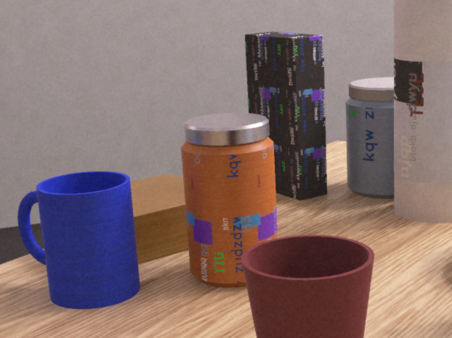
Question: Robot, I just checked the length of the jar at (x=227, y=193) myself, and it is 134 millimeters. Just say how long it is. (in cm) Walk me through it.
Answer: Real span: about 13.4 cm (as stated)
Answer: 13.4 cm
